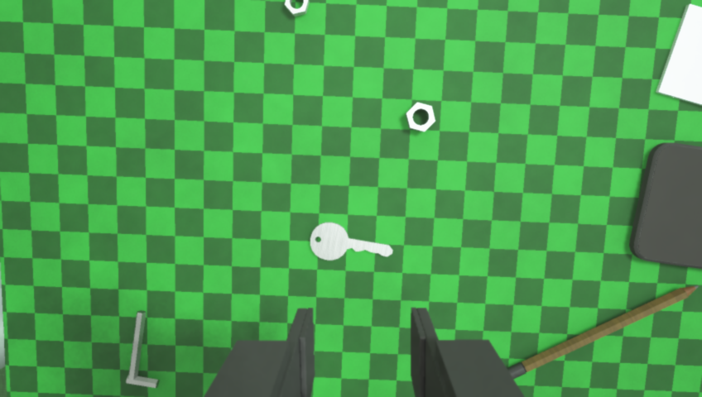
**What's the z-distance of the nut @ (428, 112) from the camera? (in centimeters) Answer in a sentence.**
The z-distance from the camera to the nut @ (428, 112) is 28.6 cm.

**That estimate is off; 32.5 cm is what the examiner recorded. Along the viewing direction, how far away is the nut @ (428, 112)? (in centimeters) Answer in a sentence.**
The camera is separated from the nut @ (428, 112) by 32.5 cm.

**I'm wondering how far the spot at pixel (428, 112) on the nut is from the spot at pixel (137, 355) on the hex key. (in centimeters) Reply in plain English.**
Straight-line distance, the spot at pixel (137, 355) on the hex key to the spot at pixel (428, 112) on the nut: 28.5 cm.

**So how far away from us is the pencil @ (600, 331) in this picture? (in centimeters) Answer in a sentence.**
The z-distance from the camera to the pencil @ (600, 331) is 34.5 cm.

